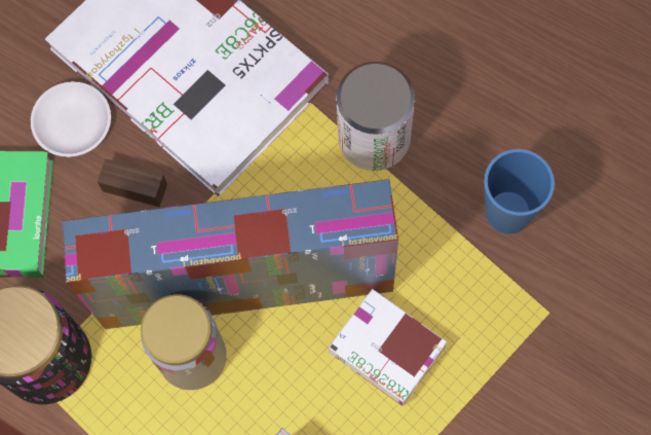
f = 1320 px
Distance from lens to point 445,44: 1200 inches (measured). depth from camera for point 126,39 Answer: ~53.4 inches
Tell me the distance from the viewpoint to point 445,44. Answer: I think there's been a mix-up: it looks like 54.2 inches, not 1200 inches.
